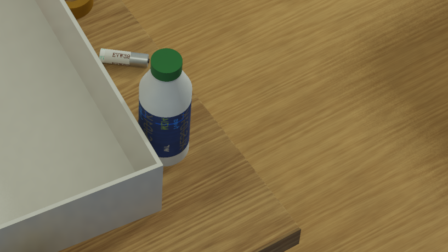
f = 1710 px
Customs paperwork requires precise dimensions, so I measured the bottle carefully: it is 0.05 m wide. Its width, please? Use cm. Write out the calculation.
True span ≈ 5.0 cm (as stated)
There's nothing to calculate: the width is 5.0 cm.
